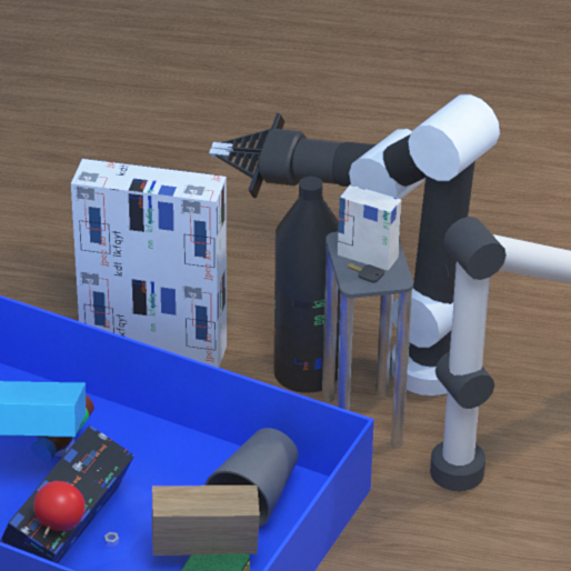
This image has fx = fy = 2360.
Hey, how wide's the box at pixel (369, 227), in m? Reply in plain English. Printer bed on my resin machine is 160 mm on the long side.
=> About 0.08 metres across.
